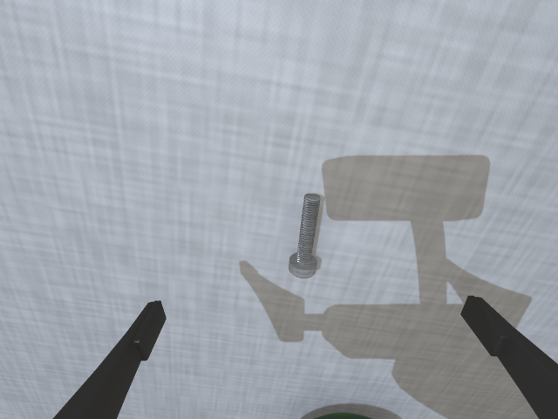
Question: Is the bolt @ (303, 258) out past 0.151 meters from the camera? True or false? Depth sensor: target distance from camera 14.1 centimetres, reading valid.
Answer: false

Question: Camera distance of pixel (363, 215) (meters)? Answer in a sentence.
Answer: Seen from the camera, pixel (363, 215) lies at a depth of 0.14 meters.

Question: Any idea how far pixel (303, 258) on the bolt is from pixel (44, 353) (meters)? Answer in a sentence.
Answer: The straight-line distance between pixel (303, 258) on the bolt and pixel (44, 353) is 0.217 meters.

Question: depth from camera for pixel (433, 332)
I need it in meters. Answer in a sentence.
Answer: The distance from the camera to pixel (433, 332) is 0.179 meters.

